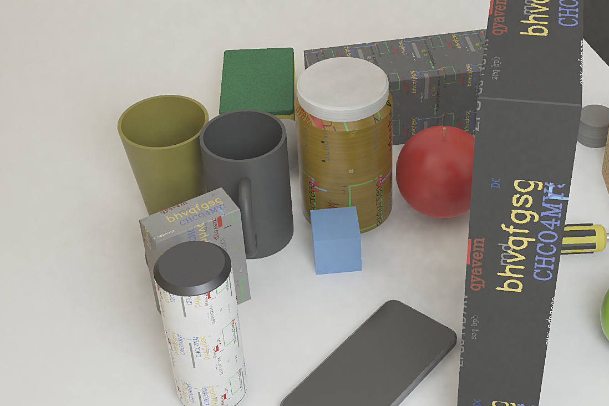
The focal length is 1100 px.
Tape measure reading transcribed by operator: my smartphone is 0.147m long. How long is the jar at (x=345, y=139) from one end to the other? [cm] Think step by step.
Depth ≈ 91.9 cm
Opposite edges: (343, 57), (343, 207)
Apparent size = 207 - 57 = 150 px
True size = depth * apparent size / focal length = 91.9 * 150 / 1100 = 12.5 cm
